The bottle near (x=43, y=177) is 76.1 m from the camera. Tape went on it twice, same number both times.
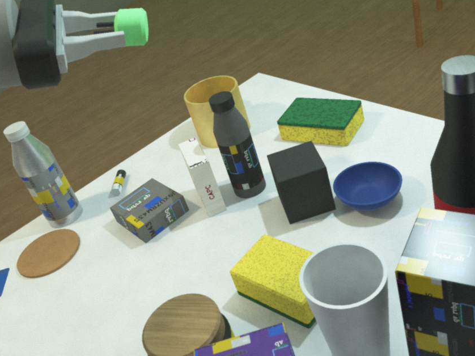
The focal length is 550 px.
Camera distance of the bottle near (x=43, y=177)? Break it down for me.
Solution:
76.1 m can't be right, so I'll go by the picture.
Real size ≈ 16.3 cm
Endpoints: (12, 124), (69, 224)
Apparent size = √((69 - 12)² + (224 - 124)²) = 115 px
Distance = focal length × real size / apparent size = 550 × 16.3 / 115 = 78.0 cm
